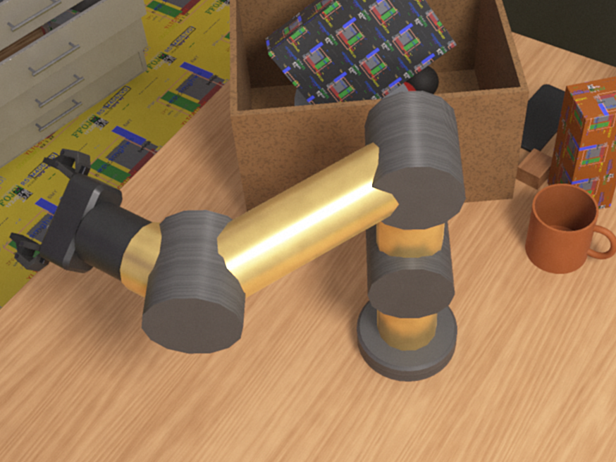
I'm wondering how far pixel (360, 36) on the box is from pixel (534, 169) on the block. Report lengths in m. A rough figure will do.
0.3 m
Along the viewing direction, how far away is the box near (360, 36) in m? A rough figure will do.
1.3 m
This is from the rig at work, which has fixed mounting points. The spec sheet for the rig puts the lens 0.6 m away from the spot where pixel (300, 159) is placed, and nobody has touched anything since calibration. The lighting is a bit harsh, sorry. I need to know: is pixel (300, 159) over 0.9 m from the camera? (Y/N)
N
